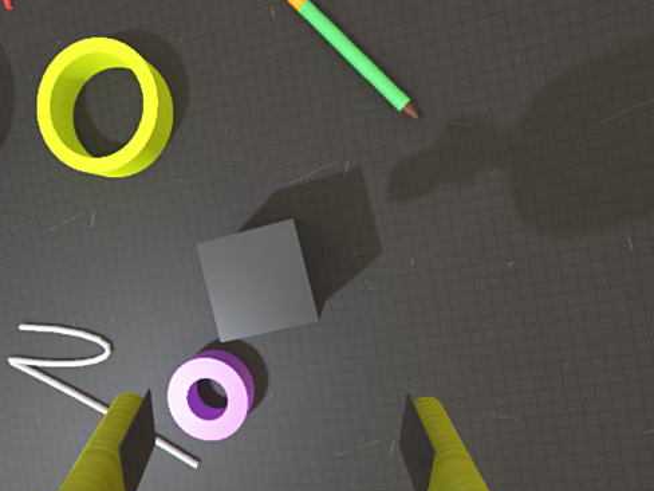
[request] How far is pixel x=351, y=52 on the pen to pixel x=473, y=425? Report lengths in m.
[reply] about 0.273 m
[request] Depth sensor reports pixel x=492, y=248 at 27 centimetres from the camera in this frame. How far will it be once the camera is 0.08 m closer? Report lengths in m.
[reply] 0.19 m
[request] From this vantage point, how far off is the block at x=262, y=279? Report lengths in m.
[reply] about 0.217 m
